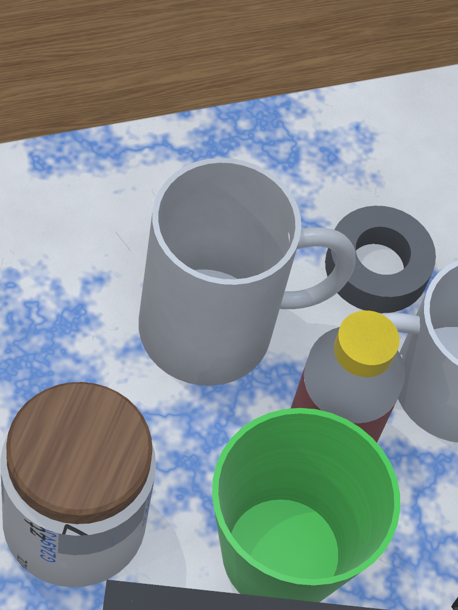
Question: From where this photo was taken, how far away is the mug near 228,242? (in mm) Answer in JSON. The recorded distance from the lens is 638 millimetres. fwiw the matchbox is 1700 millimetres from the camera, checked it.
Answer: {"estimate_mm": 638}

